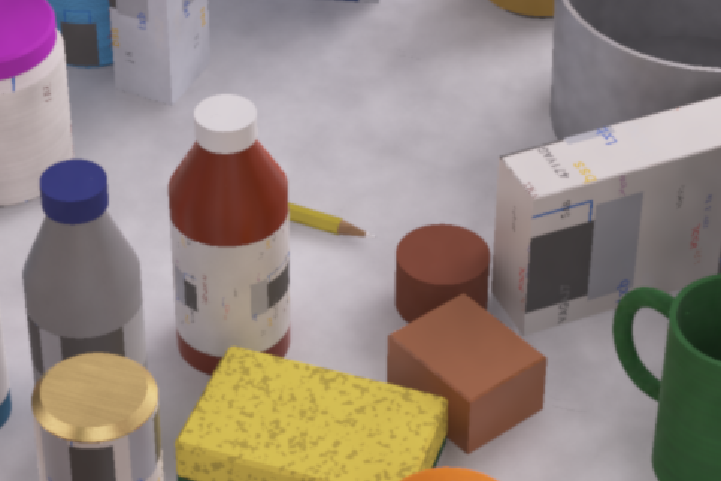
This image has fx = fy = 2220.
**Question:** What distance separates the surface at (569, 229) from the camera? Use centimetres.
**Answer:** 112

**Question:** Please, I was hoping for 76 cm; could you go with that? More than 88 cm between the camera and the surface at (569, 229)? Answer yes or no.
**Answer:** yes

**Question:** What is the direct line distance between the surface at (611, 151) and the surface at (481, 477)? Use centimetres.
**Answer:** 22

